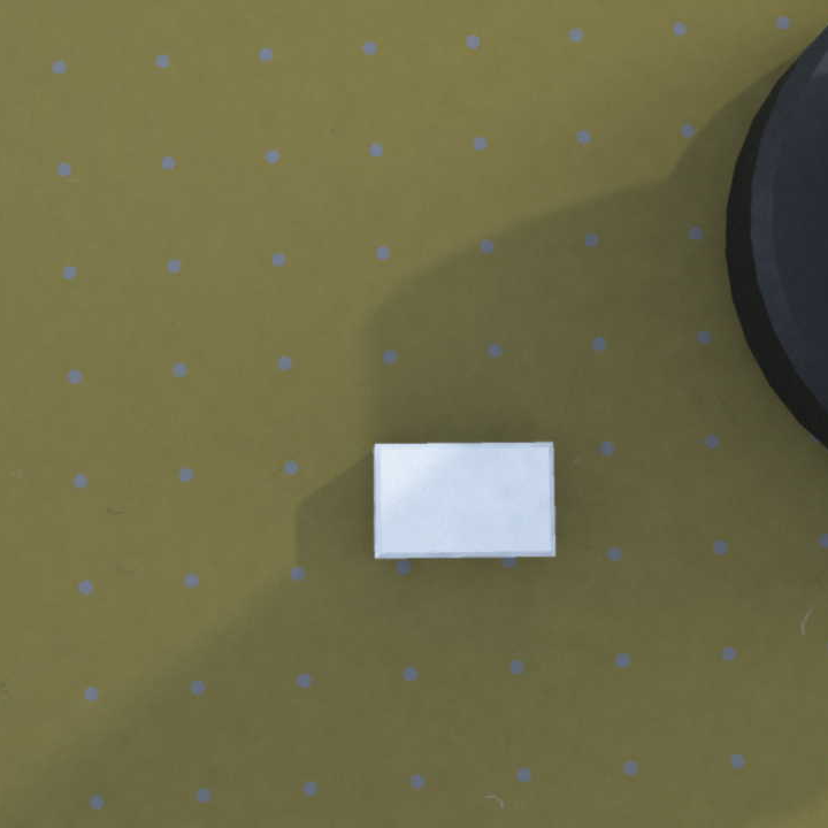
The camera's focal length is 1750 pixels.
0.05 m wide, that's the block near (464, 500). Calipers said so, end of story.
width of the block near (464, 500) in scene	0.05 m
